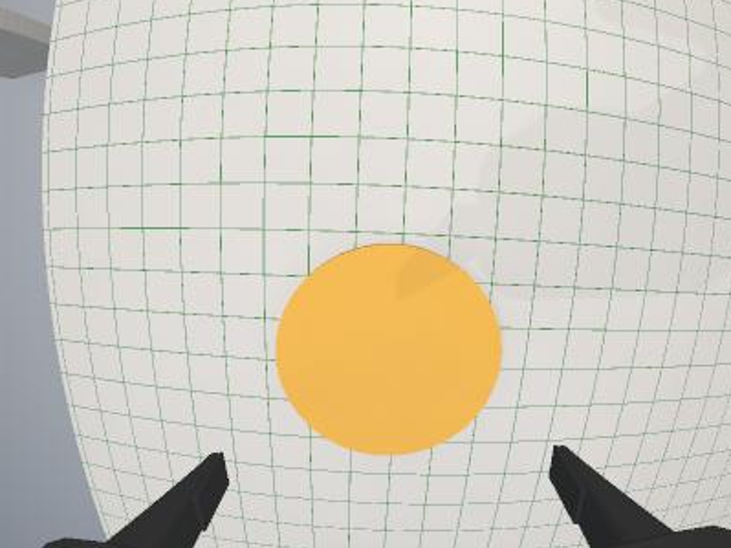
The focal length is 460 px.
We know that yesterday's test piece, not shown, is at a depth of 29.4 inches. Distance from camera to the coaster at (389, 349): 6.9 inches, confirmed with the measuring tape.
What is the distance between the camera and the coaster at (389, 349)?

That's 6.9 inches.

